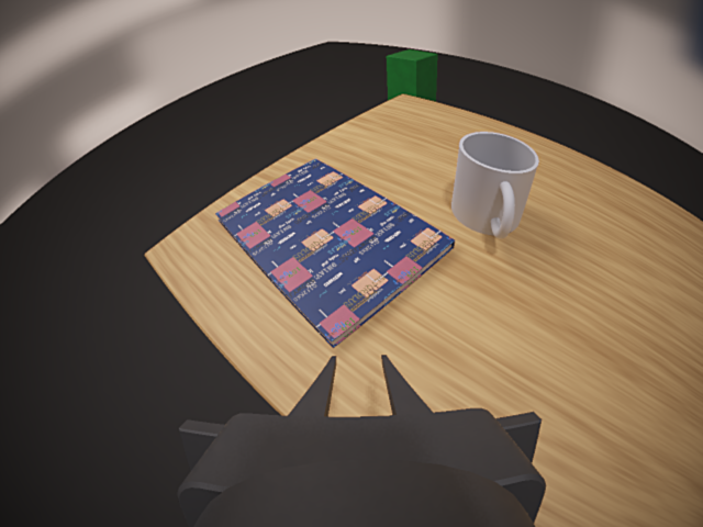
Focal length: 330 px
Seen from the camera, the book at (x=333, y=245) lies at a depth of 30.4cm.
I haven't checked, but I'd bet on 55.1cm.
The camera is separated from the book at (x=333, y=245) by 30.4cm.
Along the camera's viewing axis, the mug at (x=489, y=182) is 27cm out.
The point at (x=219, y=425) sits 7.3cm from the camera.
